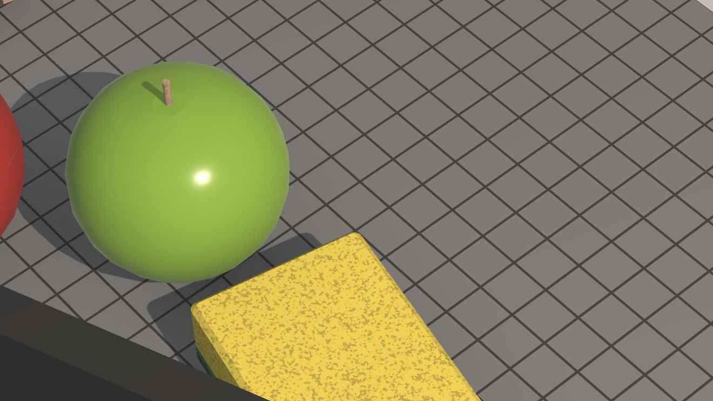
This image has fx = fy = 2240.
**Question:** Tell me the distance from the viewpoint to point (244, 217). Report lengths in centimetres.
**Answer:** 71.8 cm

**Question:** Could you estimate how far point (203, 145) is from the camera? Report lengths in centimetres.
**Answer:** 70.9 cm

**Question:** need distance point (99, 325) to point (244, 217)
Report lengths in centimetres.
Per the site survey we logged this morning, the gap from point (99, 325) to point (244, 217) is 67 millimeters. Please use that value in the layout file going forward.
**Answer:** 6.7 cm

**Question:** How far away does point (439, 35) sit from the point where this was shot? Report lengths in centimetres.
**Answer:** 82.4 cm

